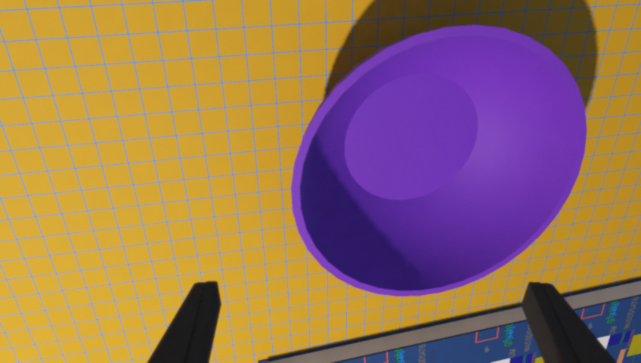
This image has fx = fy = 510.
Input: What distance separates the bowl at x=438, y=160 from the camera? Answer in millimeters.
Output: It's about 213 millimeters away.
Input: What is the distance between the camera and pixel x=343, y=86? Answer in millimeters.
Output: Maybe 153 millimeters.
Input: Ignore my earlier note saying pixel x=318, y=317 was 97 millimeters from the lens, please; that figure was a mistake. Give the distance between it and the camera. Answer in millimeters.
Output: Its depth is about 252 millimeters.
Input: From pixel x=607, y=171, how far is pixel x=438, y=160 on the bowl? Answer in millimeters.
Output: It's about 89 millimeters.
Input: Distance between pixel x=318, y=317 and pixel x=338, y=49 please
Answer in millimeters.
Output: It's about 134 millimeters.
